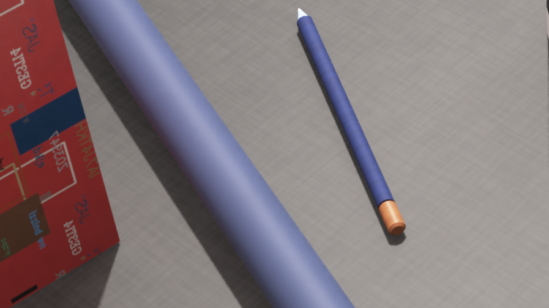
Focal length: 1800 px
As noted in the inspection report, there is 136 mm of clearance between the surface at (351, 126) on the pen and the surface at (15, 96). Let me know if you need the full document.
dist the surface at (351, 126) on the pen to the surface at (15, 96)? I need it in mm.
136 mm
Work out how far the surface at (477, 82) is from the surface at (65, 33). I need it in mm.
164 mm
